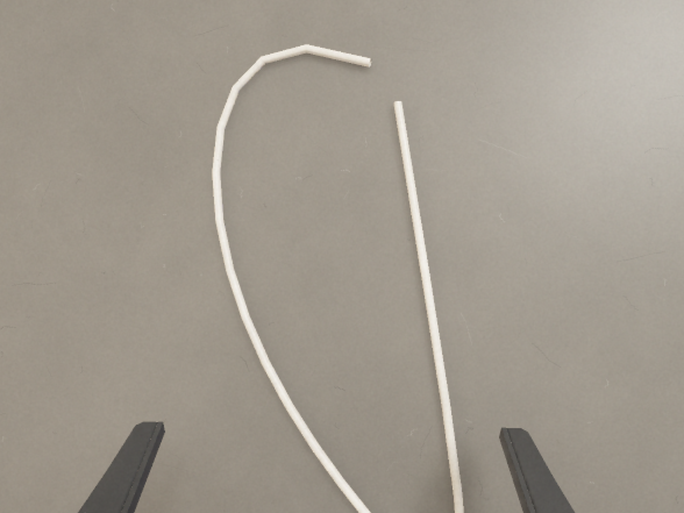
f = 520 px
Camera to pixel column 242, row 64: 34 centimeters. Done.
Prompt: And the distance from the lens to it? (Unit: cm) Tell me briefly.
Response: Using the given value, 34 cm.

